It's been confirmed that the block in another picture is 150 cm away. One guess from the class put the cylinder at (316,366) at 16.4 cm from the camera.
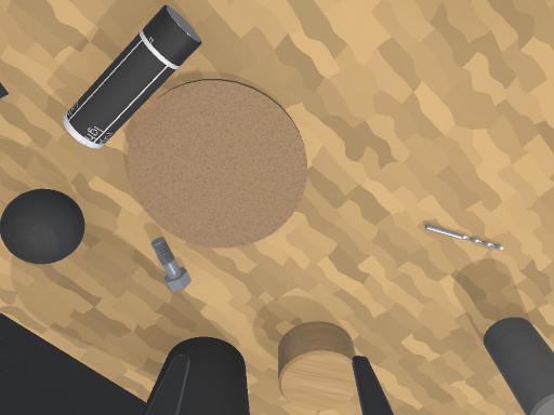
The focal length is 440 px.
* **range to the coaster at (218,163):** 22.4 cm
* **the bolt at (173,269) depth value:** 24.5 cm
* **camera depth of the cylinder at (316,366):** 25.4 cm
